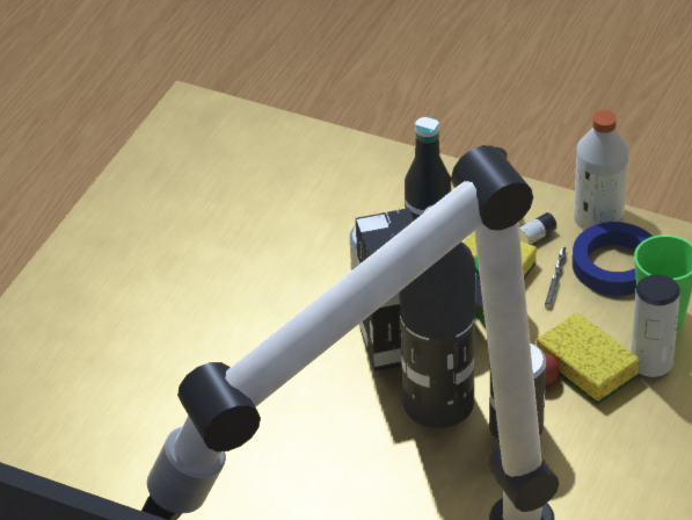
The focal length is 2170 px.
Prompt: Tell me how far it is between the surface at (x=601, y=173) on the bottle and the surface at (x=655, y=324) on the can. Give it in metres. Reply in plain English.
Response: About 0.27 m, straight-line.

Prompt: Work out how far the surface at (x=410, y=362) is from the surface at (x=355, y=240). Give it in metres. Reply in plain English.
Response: Around 0.21 m, point to point.

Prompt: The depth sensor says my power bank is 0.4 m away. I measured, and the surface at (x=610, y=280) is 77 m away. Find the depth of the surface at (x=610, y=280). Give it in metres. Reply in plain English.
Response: That 77 m doesn't fit this picture. I'd estimate 2.77 m.

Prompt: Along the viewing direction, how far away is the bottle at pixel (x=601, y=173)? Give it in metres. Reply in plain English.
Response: Roughly 2.8 m.

